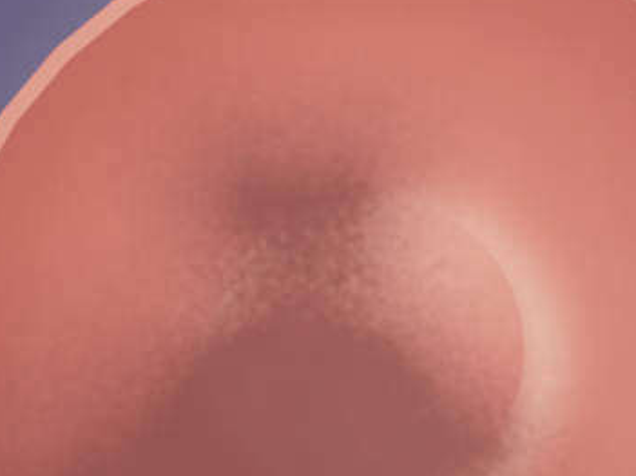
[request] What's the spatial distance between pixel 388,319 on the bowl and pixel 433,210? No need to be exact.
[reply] Approx. 0.03 metres
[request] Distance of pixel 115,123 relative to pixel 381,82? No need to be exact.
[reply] Approx. 0.06 metres
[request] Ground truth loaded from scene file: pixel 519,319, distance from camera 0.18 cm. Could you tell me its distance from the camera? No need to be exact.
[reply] About 0.18 metres, going by the photo. Is 0.18 cm a typo?
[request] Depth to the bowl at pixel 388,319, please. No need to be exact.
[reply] Approx. 0.18 metres
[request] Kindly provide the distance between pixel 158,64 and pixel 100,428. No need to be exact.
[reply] Approx. 0.08 metres
